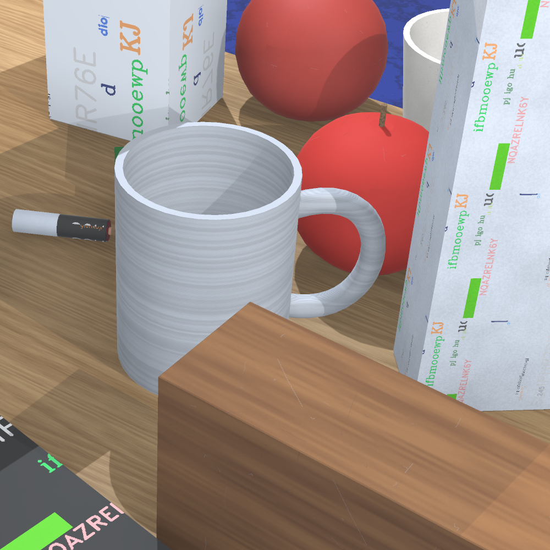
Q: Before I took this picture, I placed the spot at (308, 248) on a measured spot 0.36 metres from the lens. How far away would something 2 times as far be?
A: 0.72 metres
